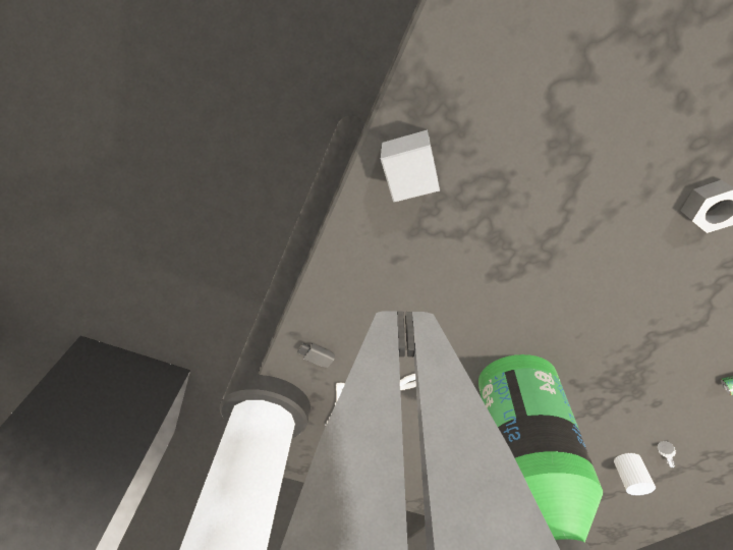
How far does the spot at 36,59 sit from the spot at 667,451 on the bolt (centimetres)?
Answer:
Around 155.5 cm.
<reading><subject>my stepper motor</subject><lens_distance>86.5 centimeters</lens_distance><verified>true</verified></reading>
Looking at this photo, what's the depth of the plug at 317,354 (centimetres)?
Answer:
Close to 35.1 cm.
